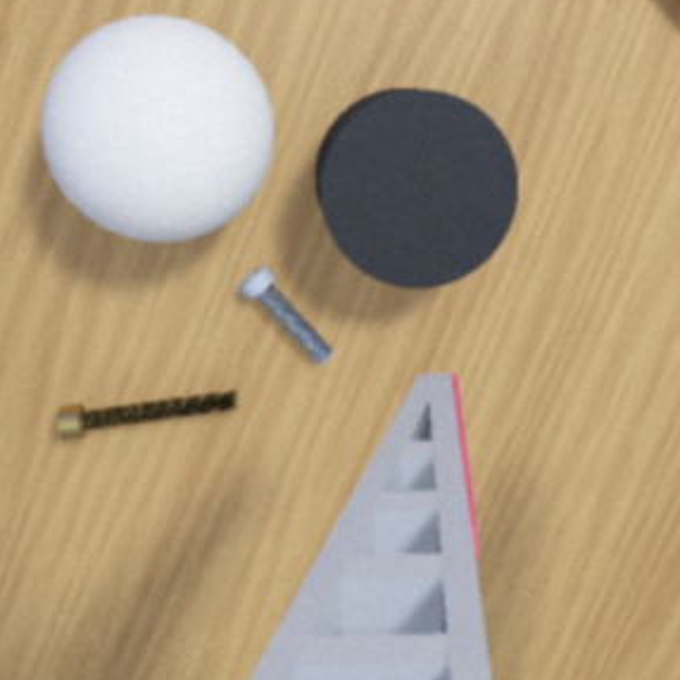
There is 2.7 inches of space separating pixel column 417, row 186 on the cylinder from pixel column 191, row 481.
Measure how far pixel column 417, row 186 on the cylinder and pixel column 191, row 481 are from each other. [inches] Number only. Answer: 2.7
